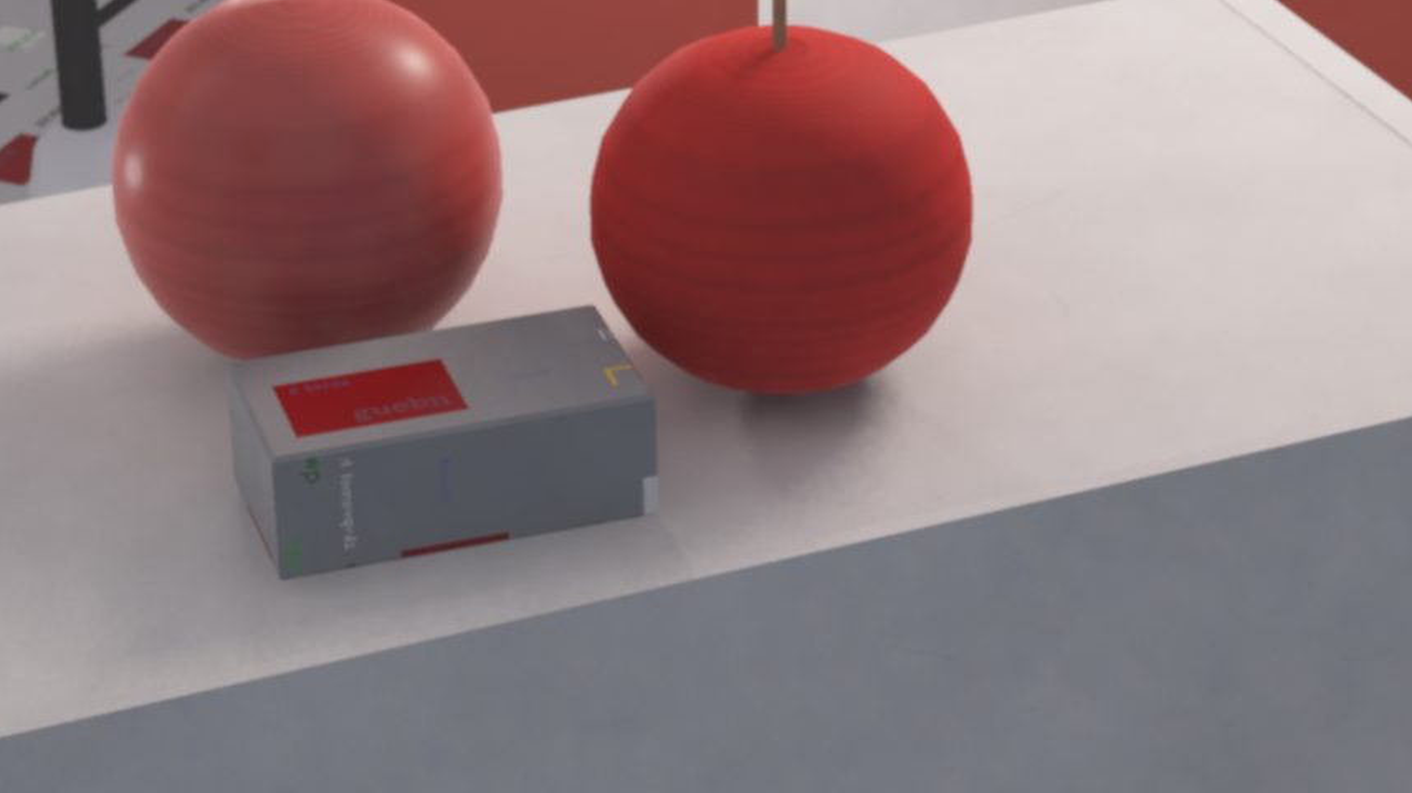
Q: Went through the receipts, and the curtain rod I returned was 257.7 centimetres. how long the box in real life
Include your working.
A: Distance ~ 68.2 cm
Edges: (233, 475), (656, 405)
Span in pixels = sqrt((656 - 233)**2 + (475 - 405)**2) = 429 px
Focal length ~ 4230 px
Real span = distance * span in pixels / focal length = 68.2 * 429 / 4230 = 6.9 cm
